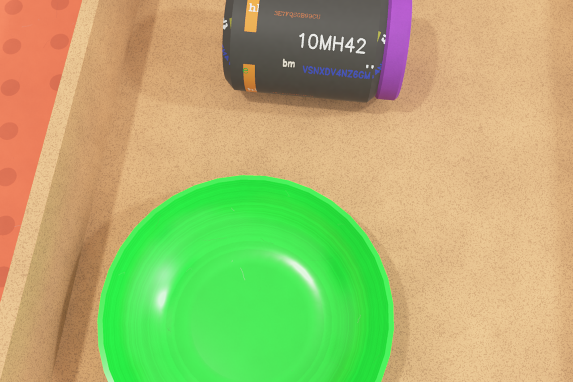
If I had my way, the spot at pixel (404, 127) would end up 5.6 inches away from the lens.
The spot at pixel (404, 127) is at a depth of 18.3 inches.
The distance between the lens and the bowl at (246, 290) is 16.5 inches.
